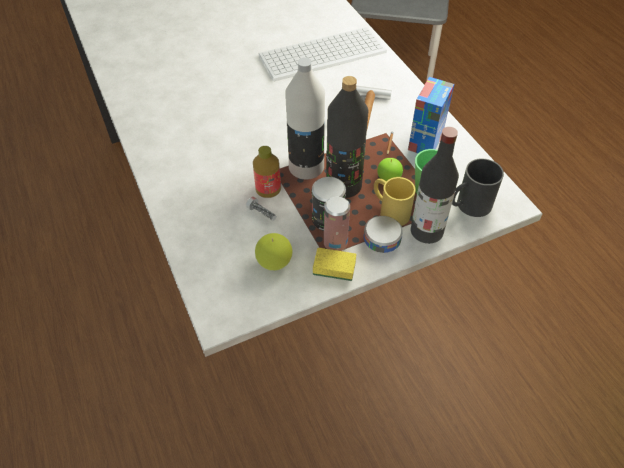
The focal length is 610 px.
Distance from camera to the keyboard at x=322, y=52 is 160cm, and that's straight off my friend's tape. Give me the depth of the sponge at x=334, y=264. That's 117cm.
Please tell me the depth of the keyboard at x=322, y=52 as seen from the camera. That's 160cm.
